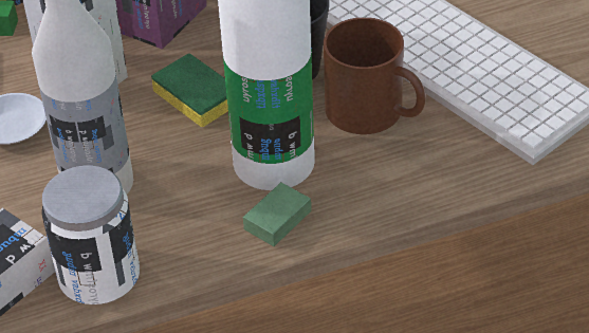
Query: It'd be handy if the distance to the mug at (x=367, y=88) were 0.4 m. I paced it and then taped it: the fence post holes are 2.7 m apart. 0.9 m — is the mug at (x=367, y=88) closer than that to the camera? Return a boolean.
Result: False
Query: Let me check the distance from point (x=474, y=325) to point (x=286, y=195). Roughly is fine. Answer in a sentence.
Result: A string stretched from point (x=474, y=325) to point (x=286, y=195) would measure 1 m.
